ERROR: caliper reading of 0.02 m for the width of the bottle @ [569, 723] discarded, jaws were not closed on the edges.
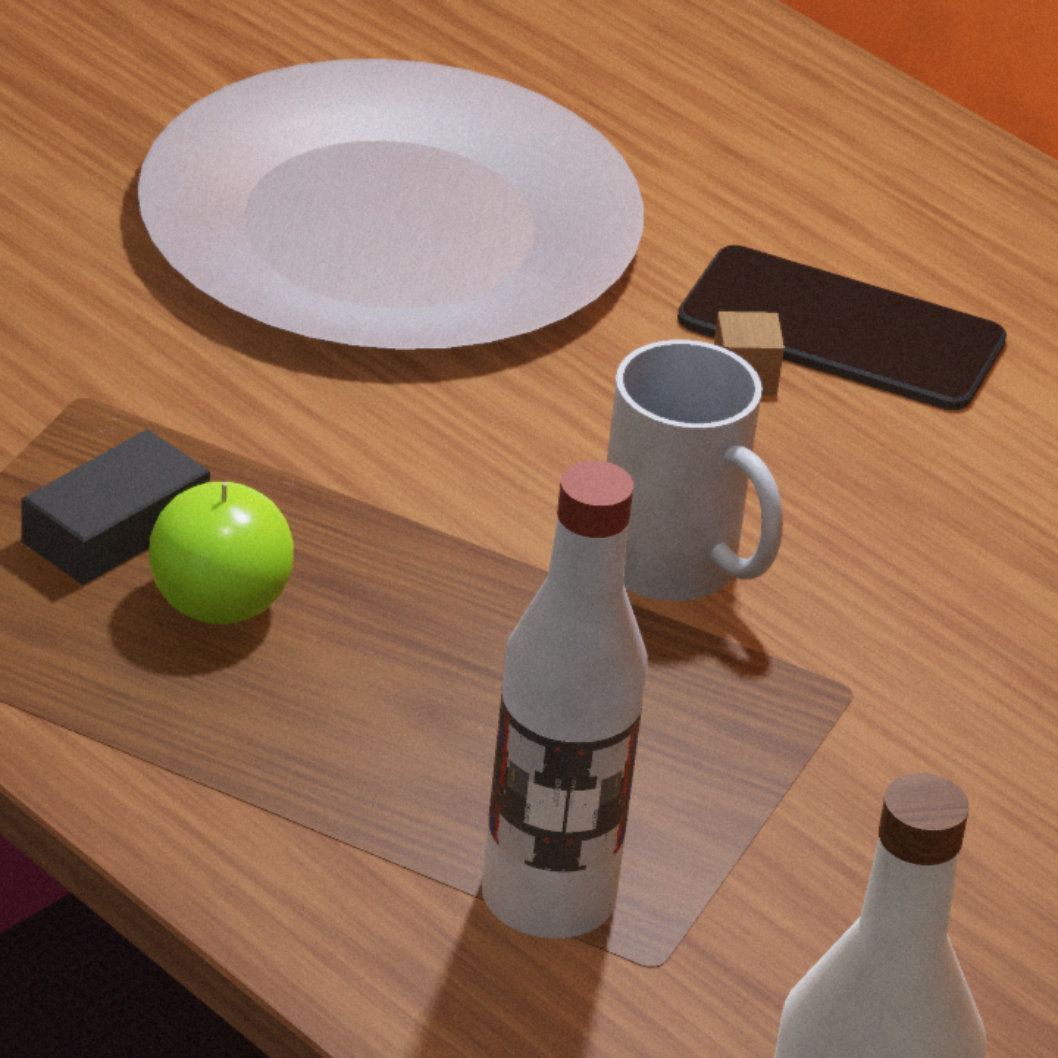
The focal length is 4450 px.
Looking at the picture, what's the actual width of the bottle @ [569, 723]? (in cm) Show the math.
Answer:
Depth ~ 188.2 cm
Endpoints: (501, 690), (641, 707)
Size in pixels = sqrt((641 - 501)**2 + (707 - 690)**2) = 141 px
True size = depth * size in pixels / focal length = 188.2 * 141 / 4450 = 6.0 cm
